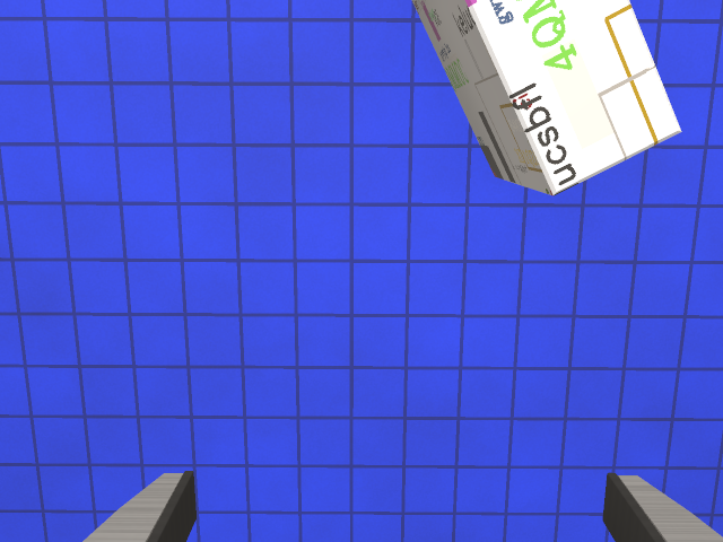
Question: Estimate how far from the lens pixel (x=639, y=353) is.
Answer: About 21.6 cm from the camera.

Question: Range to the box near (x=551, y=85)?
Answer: Its depth is about 13.3 cm.

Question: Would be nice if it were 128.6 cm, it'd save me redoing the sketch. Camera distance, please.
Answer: Roughly 13.3 cm from the viewpoint.

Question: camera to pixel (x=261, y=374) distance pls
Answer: It's 21.8 cm away.

